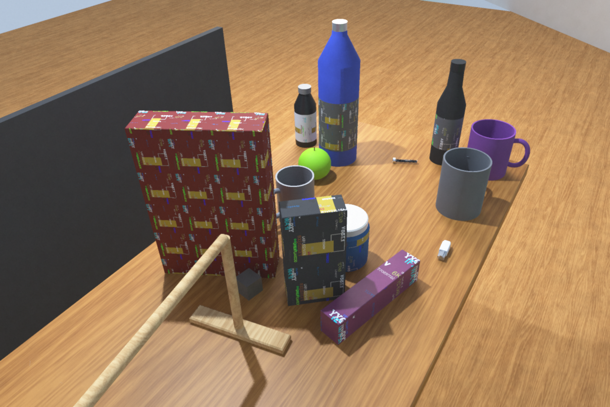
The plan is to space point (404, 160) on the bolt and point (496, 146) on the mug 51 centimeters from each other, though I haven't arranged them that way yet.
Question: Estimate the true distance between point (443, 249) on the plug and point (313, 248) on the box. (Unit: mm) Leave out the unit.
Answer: 273

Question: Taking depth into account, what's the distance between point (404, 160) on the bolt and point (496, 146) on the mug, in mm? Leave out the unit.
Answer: 202

